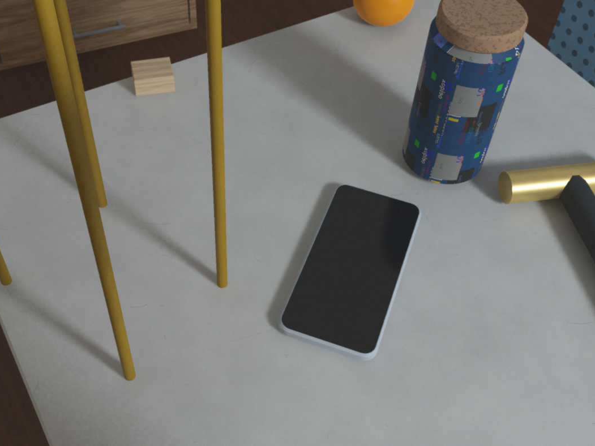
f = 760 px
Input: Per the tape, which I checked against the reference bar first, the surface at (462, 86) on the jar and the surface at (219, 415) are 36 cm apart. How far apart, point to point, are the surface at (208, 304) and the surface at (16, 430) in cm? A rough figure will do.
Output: 119 cm
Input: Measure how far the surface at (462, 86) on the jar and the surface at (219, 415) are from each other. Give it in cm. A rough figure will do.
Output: 36 cm
